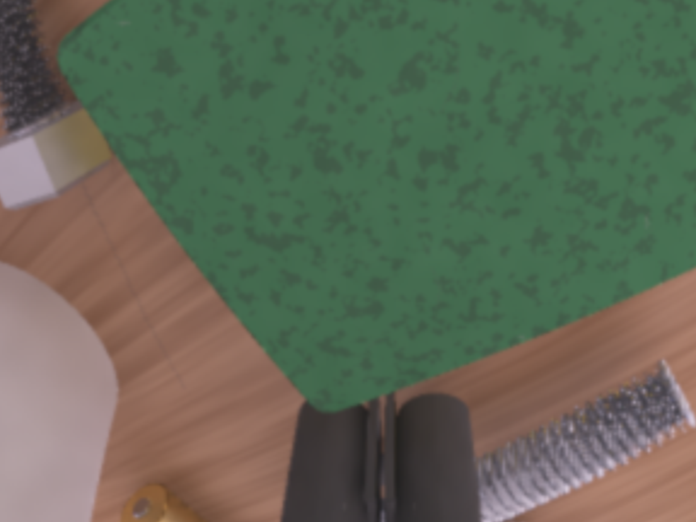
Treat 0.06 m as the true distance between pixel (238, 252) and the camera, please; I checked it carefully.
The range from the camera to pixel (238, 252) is 0.06 m.
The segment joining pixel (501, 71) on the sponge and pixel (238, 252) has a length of 0.034 m.
